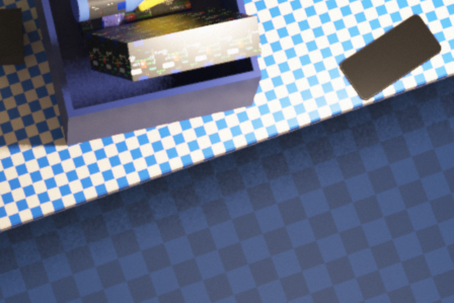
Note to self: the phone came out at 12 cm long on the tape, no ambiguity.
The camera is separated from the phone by 370 cm.
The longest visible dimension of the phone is 12 cm.
